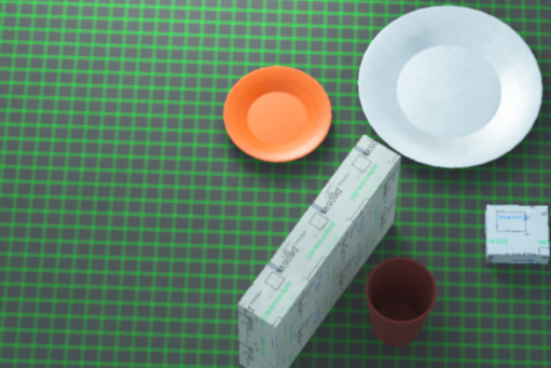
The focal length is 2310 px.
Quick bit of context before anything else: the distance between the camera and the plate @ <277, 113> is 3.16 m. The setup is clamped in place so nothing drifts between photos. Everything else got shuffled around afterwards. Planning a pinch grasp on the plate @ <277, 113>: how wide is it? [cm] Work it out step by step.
Depth ≈ 316.0 cm (from the question)
Edges: (224, 114), (330, 114)
Size in the image = 330 - 224 = 106 px
True size = depth · size in the image / focal length = 316.0 · 106 / 2310 = 14.5 cm
